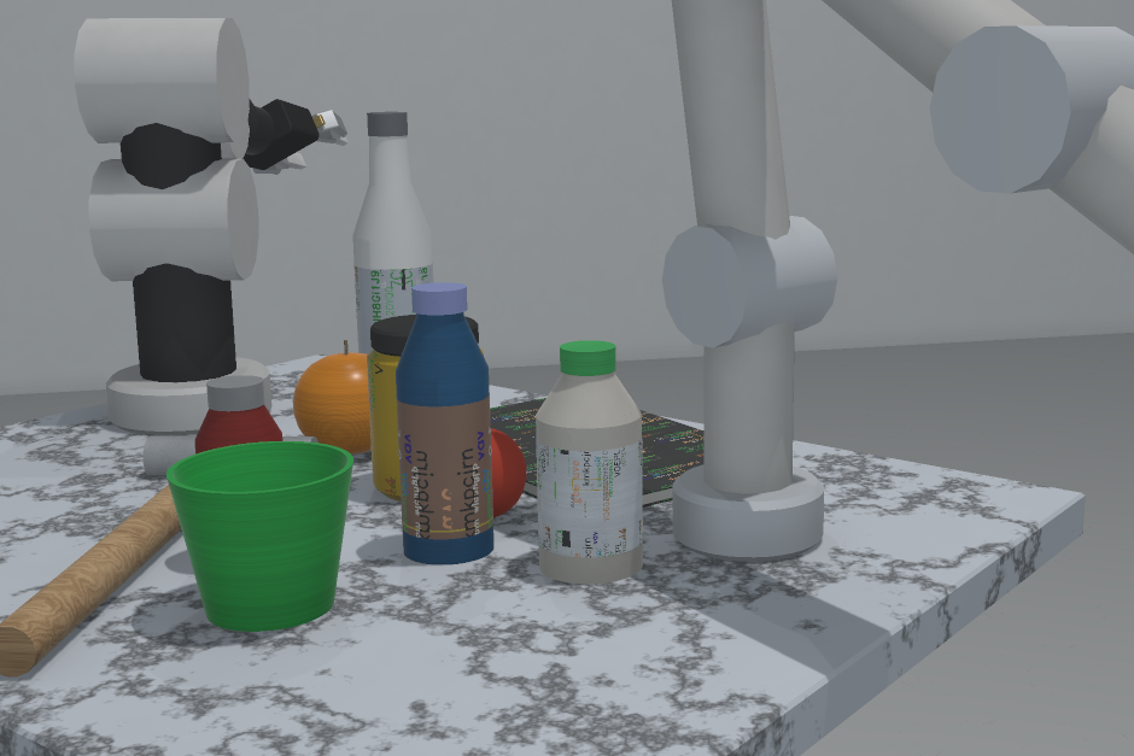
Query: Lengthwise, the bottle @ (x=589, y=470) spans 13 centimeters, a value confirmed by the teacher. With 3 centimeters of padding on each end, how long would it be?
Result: 19 centimeters.
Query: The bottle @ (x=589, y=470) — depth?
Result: Roughly 75.7 centimeters.
